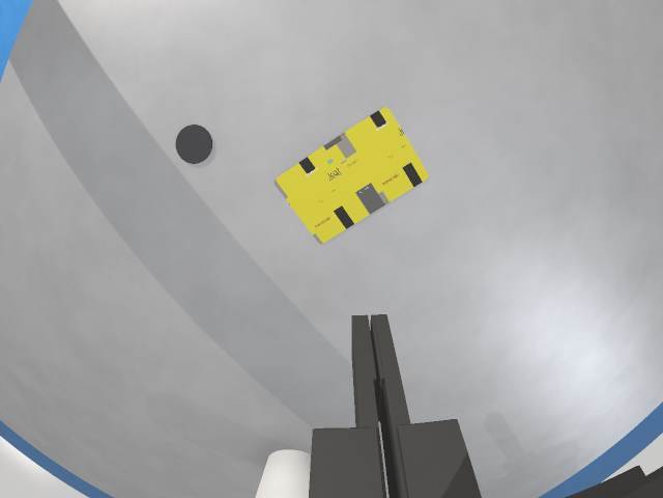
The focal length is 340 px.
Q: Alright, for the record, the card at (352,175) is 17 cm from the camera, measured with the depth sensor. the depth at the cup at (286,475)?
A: 24.2 cm
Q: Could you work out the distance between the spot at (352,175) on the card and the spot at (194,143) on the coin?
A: 8.4 cm
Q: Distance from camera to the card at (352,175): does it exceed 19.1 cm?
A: no
